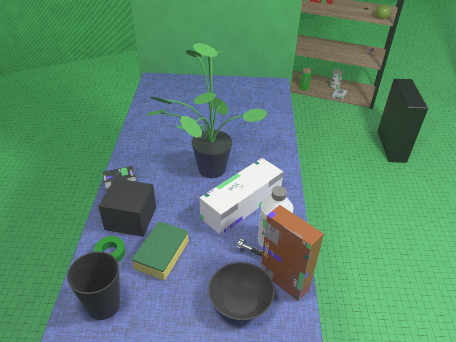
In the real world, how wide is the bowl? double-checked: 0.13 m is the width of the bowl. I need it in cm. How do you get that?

True size ~ 13.0 cm (from the question)
Answer: 13.0 cm
